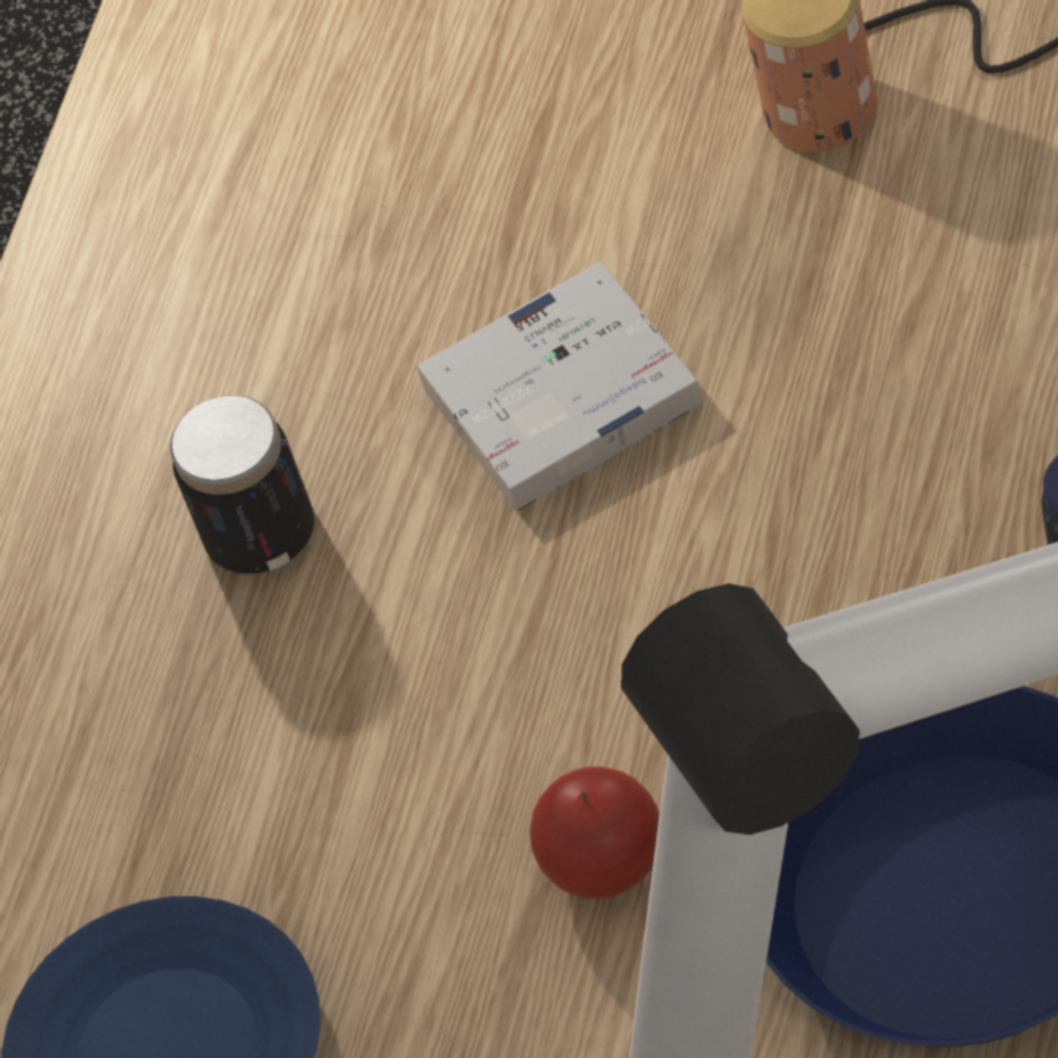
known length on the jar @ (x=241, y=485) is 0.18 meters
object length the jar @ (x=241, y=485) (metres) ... 0.18
